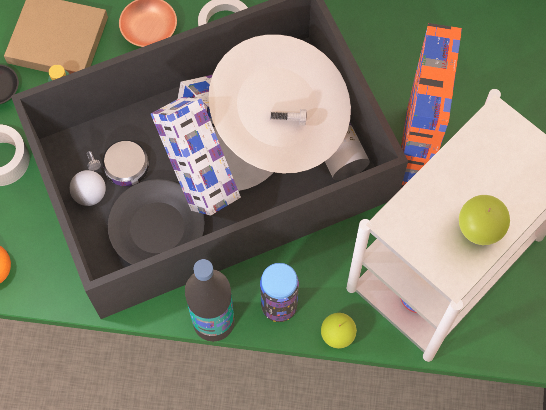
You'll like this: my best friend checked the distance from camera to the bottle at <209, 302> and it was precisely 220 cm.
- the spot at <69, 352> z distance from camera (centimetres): 350
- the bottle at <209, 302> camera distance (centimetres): 220
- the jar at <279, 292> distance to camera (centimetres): 228
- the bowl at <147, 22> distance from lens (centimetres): 276
